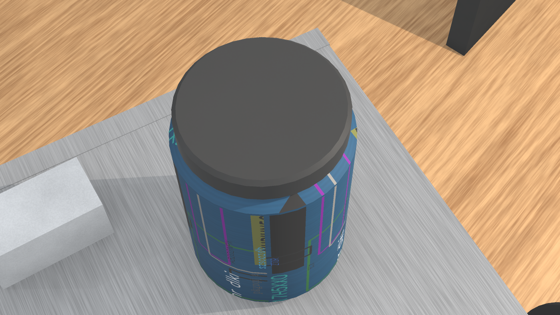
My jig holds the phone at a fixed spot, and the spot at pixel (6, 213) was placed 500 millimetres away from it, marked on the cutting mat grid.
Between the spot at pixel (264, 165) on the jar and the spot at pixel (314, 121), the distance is 35 millimetres.
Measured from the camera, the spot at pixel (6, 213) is 500 millimetres away.
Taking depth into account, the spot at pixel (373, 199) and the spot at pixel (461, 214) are 1367 millimetres apart.
